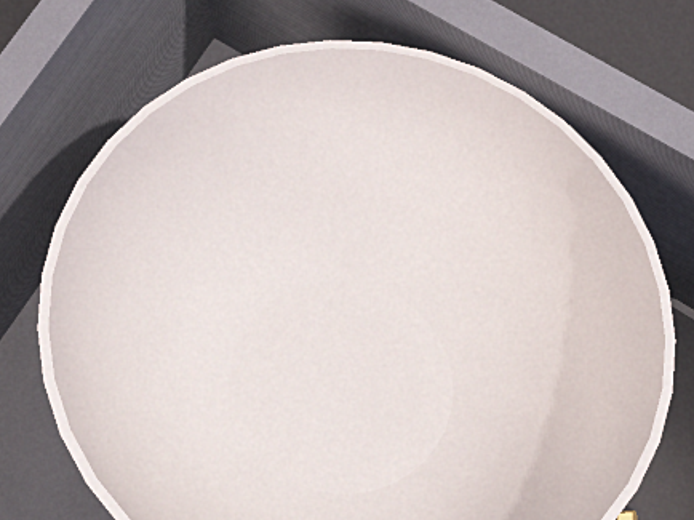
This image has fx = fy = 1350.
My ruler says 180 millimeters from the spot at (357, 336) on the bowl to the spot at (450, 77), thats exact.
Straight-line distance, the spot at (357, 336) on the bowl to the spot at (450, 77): 180 millimeters.
